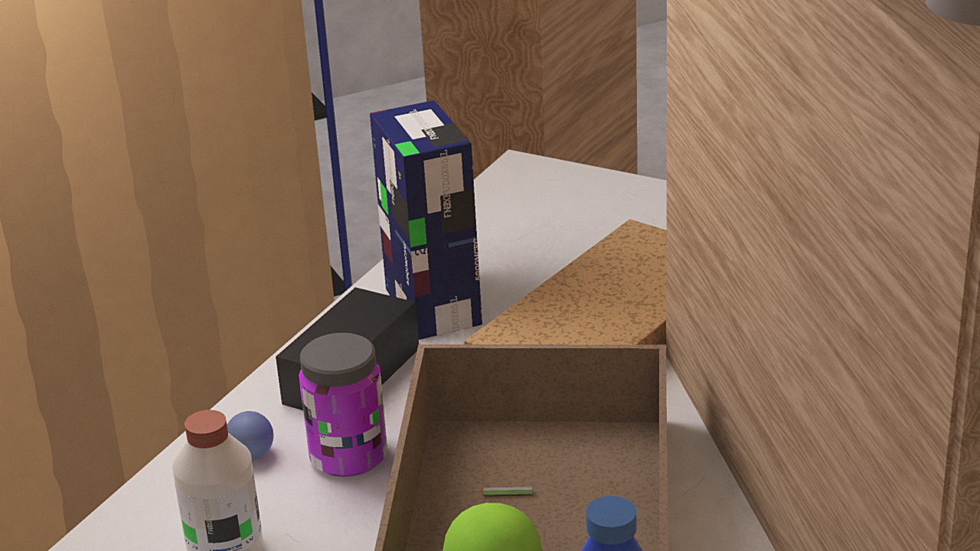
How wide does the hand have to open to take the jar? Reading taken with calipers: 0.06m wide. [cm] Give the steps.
Real span: about 6.0 cm (your figure)
Answer: 6.0 cm
